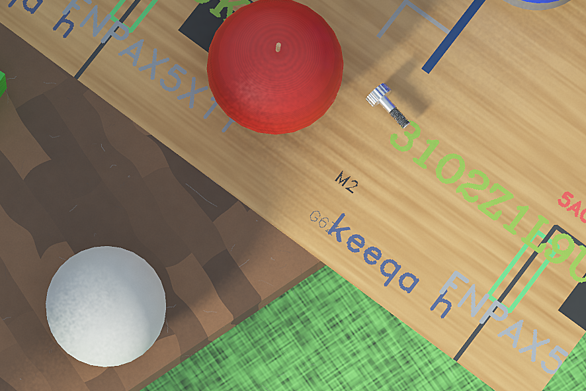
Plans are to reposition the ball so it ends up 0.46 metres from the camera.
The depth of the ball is 1.86 metres.
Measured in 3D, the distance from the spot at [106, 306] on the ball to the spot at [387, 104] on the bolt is 0.21 metres.
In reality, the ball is 0.07 metres wide.
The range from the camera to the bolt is 1.94 metres.
